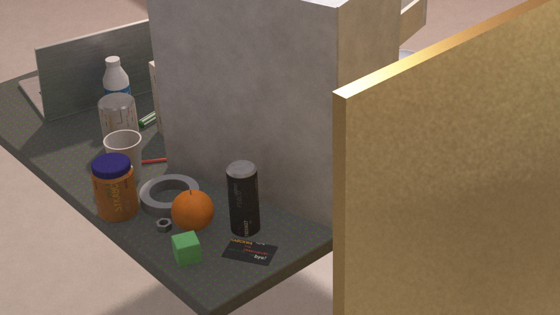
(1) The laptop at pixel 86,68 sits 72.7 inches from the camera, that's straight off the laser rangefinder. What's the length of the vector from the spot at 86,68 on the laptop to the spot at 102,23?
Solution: about 99.3 inches
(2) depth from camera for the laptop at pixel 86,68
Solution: 72.7 inches
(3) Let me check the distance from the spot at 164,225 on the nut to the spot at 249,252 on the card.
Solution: about 6.7 inches
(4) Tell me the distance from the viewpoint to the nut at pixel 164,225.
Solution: about 60.4 inches
